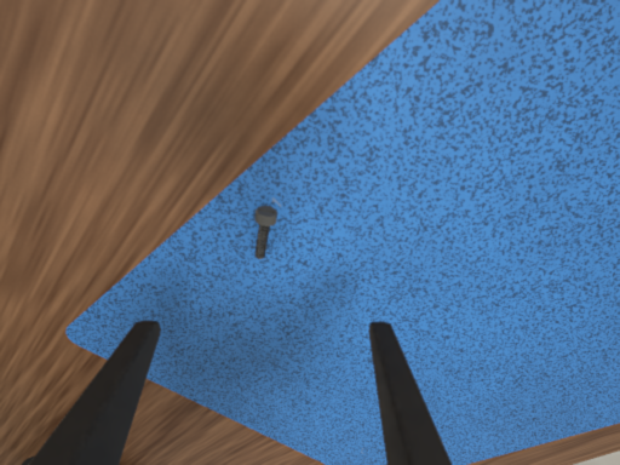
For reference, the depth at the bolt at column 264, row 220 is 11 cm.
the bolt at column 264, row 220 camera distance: 11 cm
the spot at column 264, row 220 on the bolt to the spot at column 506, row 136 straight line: 8.1 cm
